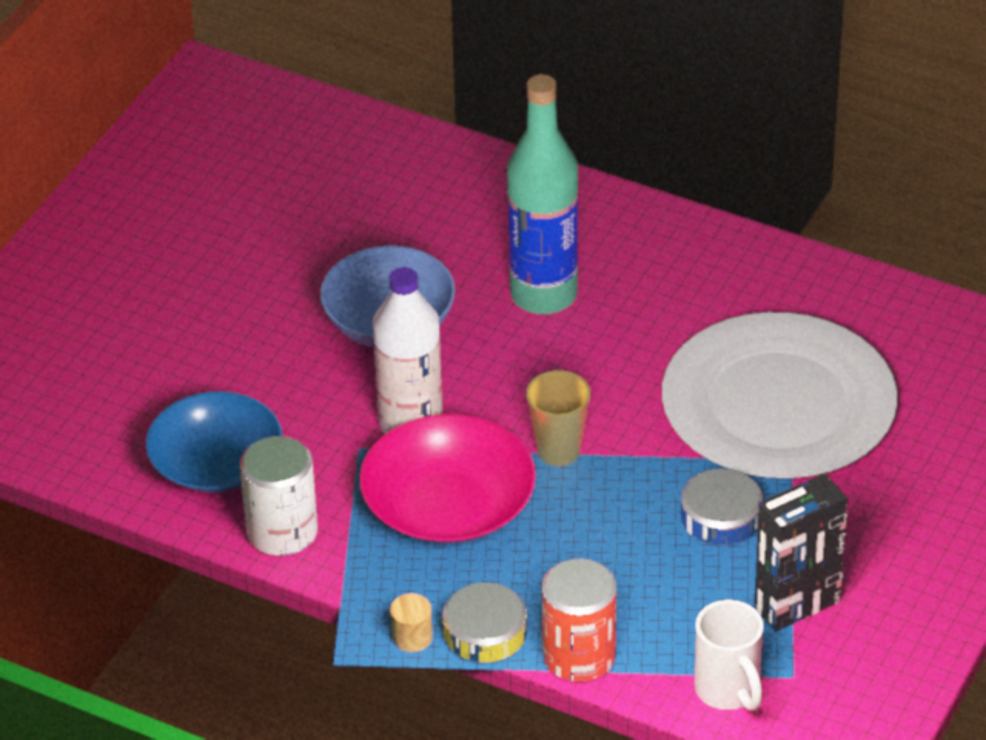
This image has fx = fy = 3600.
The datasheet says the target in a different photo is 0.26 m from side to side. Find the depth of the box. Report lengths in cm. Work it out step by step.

Physical size ~ 8.9 cm
Opposite edges: (756, 550), (841, 554)
Size in the image = sqrt((841 - 756)**2 + (554 - 550)**2) = 85 px
Depth = focal length * physical size / size in the image = 3600 * 8.9 / 85 = 376.9 cm
